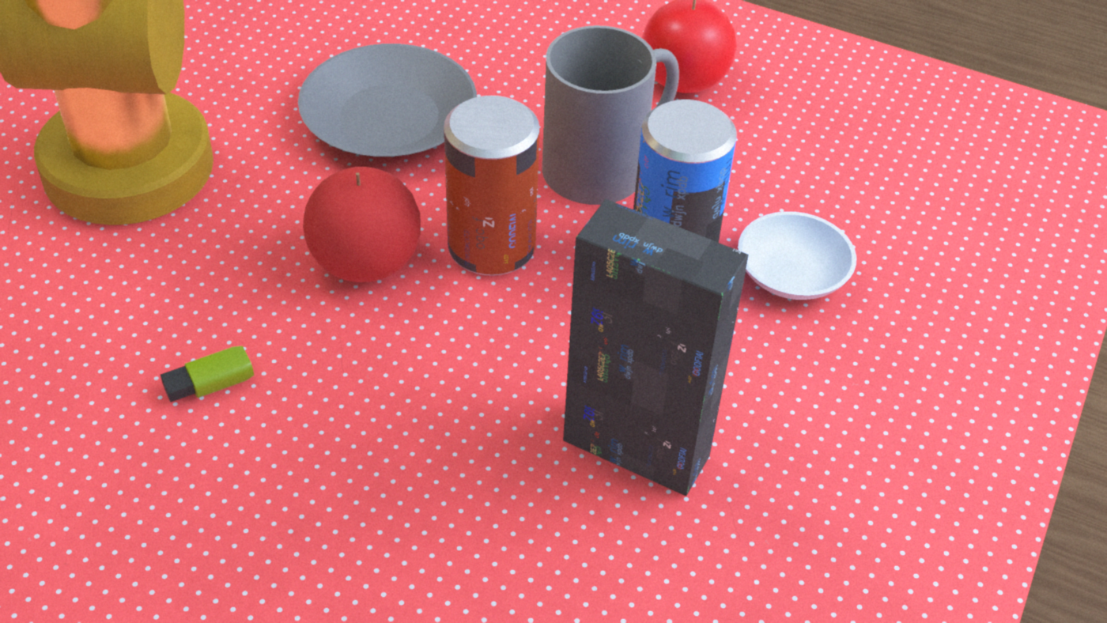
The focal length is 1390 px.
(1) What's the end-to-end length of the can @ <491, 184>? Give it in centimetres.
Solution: Approximately 13.2 cm
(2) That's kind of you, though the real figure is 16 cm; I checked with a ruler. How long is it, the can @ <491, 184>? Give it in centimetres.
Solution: 16 cm
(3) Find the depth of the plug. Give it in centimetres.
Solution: Approximately 113.9 cm
